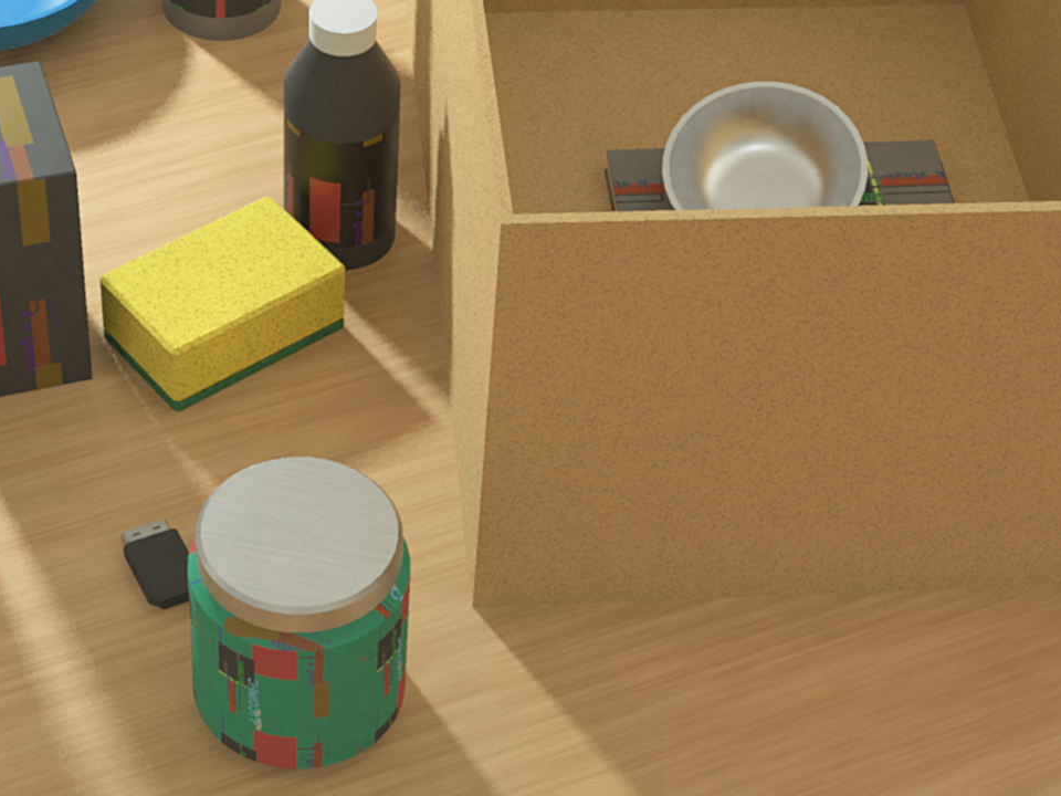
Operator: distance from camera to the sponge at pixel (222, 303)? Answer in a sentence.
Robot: The camera is 48.4 inches from the sponge at pixel (222, 303).
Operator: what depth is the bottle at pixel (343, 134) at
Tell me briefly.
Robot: Close to 48.9 inches.
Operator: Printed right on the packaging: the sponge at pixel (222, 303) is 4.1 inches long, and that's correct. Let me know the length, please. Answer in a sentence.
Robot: It's 4.1 inches long.
